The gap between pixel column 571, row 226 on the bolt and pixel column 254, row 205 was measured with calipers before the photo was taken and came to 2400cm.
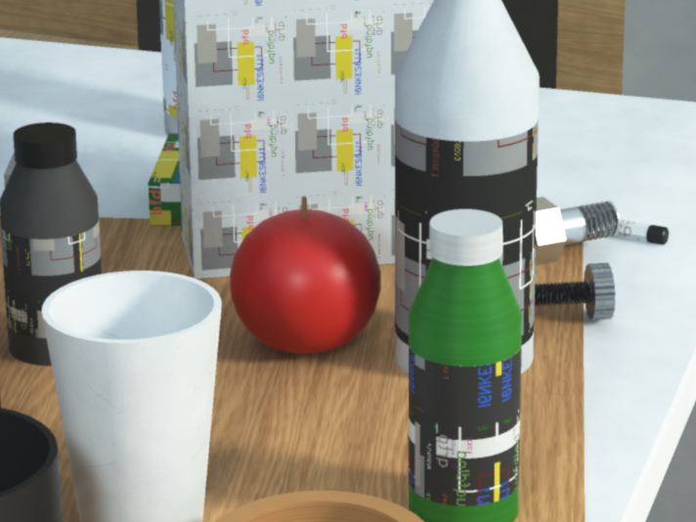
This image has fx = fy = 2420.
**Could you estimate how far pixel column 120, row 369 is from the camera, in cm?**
97.4cm

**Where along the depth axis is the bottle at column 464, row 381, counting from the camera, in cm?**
99.8cm

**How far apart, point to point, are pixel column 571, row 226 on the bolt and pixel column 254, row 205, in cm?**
2400cm can't be right. It looks like about 17.1cm.

